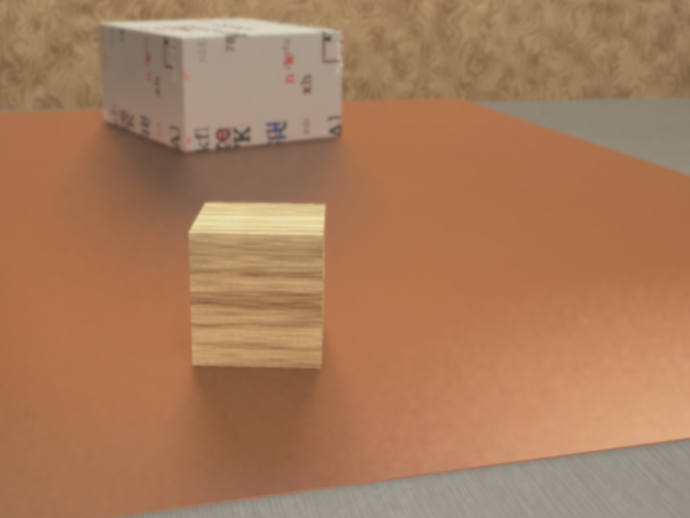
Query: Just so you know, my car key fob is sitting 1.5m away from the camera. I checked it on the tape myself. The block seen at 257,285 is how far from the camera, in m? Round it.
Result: 0.23m.
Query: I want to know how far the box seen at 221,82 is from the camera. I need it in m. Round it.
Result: 0.49m.
